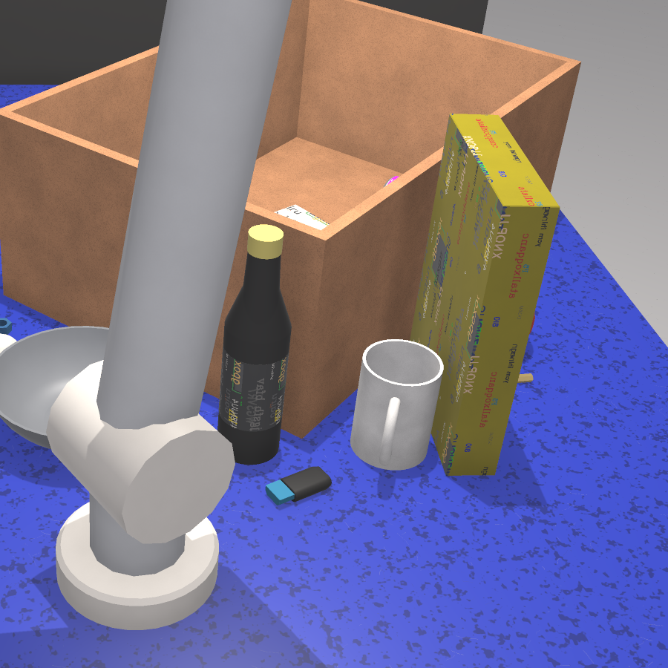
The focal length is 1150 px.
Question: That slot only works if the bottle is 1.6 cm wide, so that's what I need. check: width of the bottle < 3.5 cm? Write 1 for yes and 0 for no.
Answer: 0

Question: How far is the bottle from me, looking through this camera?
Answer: 101.1 cm

